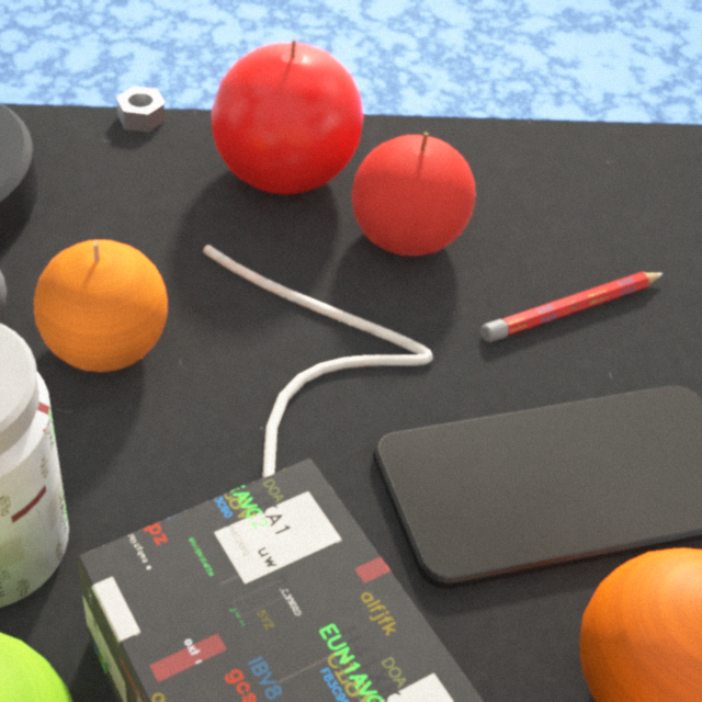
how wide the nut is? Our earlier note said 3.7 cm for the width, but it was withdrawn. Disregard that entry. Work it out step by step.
Distance from the camera ≈ 61.2 cm
Endpoints: (117, 109), (163, 109)
Span in the image = 163 - 117 = 46 px
Focal length ≈ 1010 px
True span = distance from the camera * span in the image / focal length = 61.2 * 46 / 1010 = 2.8 cm
